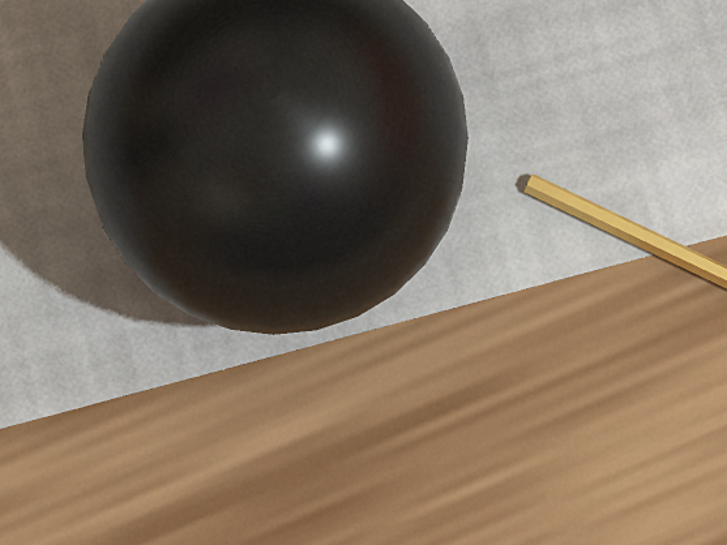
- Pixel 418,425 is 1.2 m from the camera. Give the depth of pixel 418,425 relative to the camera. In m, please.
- It's 1.2 m away.
